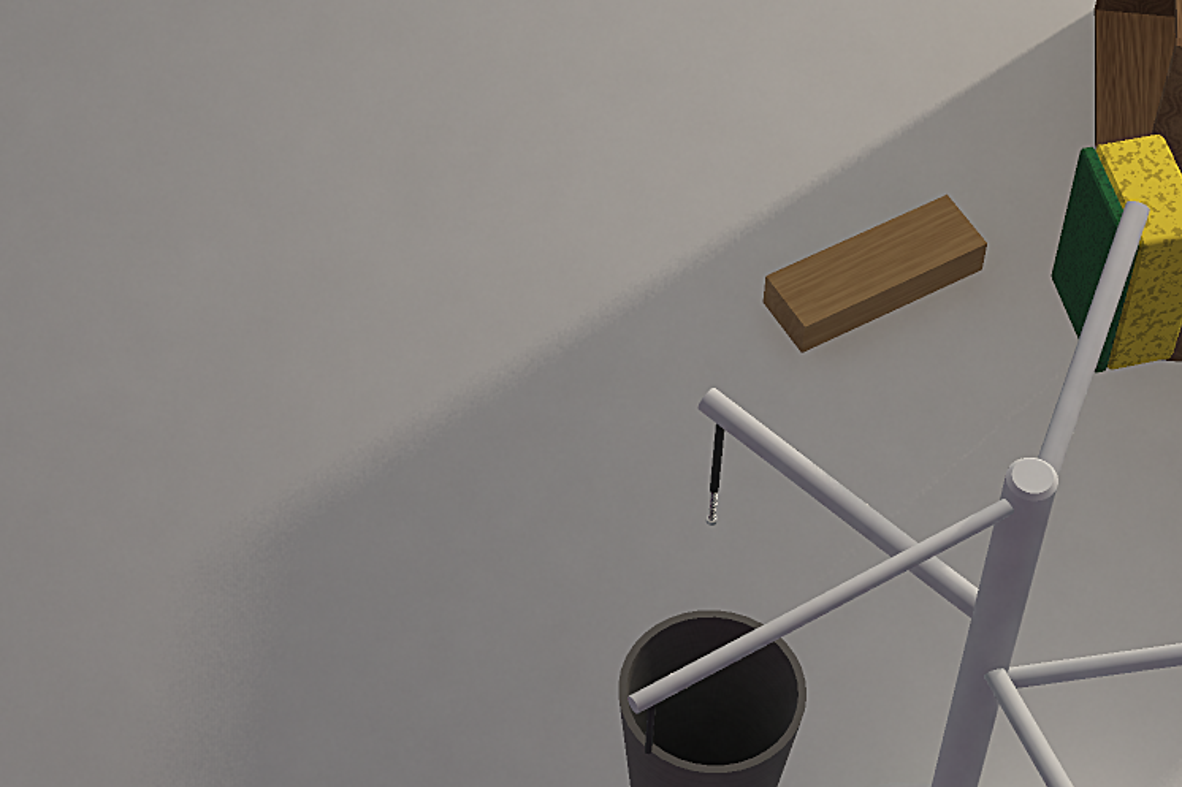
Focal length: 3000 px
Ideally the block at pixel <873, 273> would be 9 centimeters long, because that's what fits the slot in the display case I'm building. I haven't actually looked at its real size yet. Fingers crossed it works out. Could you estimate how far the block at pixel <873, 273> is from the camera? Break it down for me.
Actual size ≈ 12.2 cm
Edge pixels: (776, 317), (973, 227)
Apparent size = √((973 − 776)² + (317 − 227)²) = 217 px
Distance = focal length × actual size / apparent size = 3000 × 12.2 / 217 = 168.7 cm
